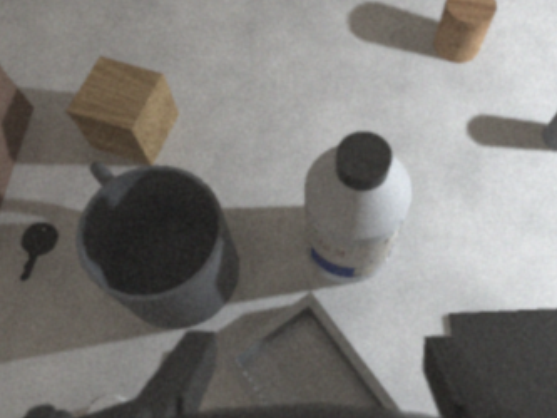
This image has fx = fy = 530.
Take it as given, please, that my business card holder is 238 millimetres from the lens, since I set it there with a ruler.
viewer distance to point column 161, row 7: 504 millimetres
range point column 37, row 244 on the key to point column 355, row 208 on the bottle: 251 millimetres
